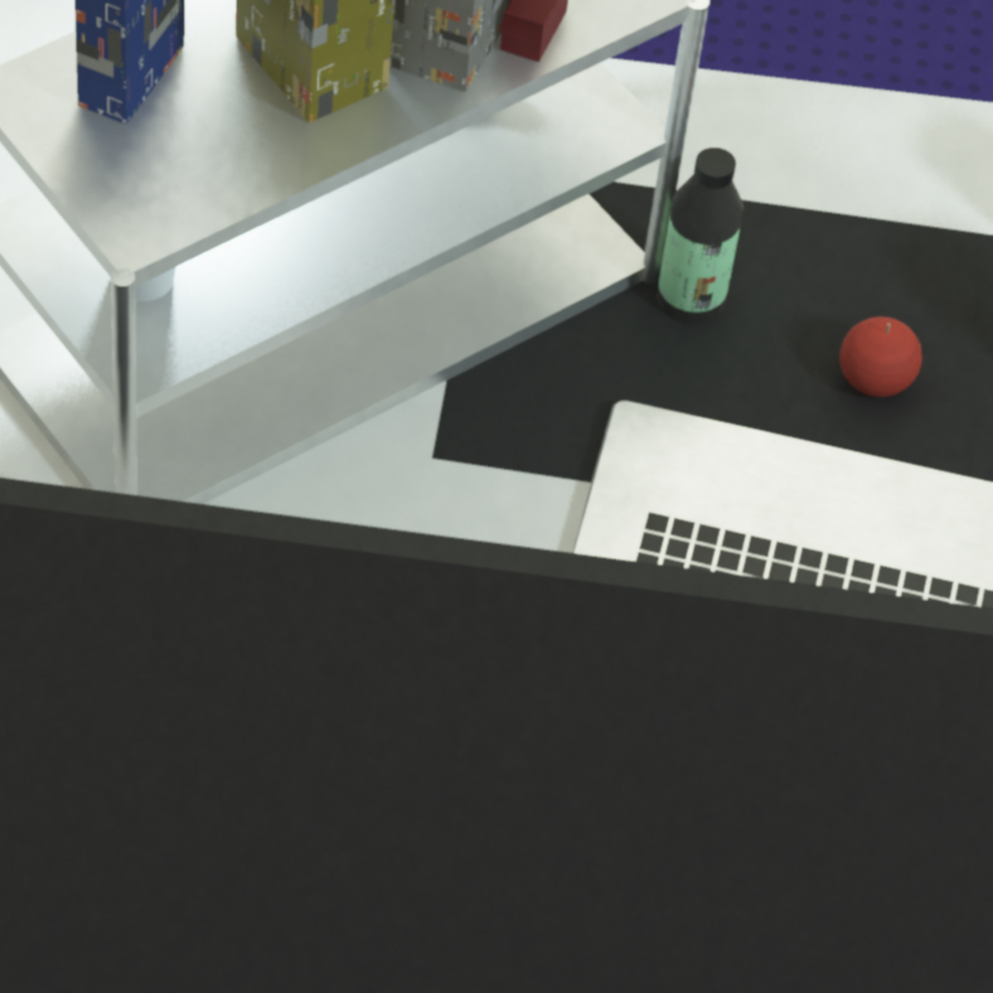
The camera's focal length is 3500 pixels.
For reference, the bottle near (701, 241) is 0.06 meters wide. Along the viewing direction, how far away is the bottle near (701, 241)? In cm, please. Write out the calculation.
True span ≈ 6.0 cm, as given
Opposite edges: (667, 229), (736, 241)
Apparent span = √((736 - 667)² + (241 - 229)²) = 70 px
Distance = focal length × true span / apparent span = 3500 × 6.0 / 70 = 300.0 cm
